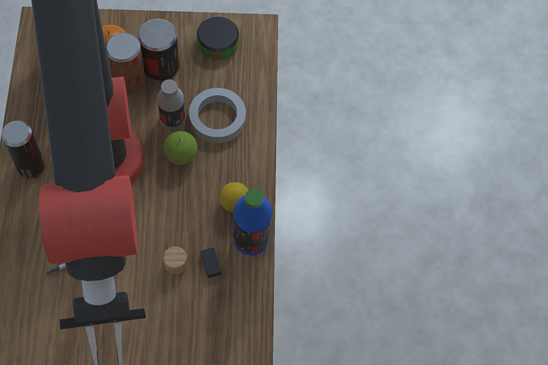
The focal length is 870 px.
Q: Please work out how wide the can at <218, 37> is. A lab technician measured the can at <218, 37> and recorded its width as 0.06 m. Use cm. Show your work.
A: Actual size = 6.0 cm (as stated)
There's nothing to calculate: the width is 6.0 cm.
